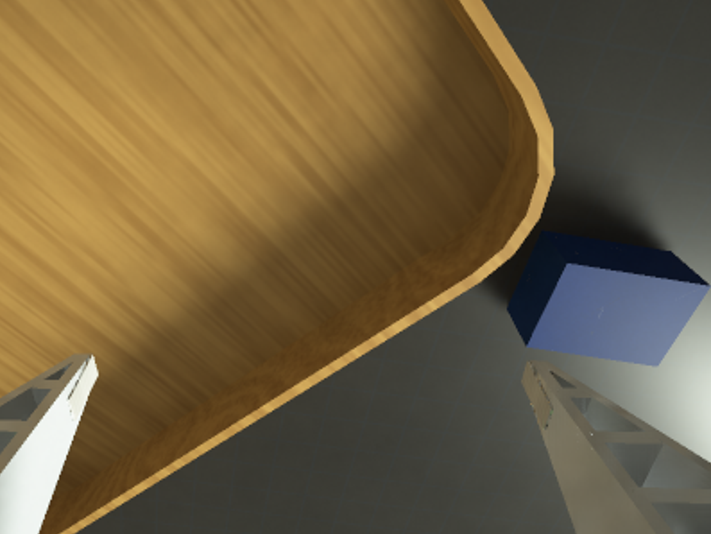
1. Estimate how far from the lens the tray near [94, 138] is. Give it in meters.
0.146 meters
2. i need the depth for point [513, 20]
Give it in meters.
0.143 meters
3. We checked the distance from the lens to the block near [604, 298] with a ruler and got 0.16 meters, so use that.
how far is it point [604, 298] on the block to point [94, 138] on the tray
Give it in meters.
0.147 meters
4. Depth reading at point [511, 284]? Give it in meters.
0.179 meters
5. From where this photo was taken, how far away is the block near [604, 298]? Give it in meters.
0.16 meters
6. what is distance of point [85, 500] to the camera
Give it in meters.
0.2 meters
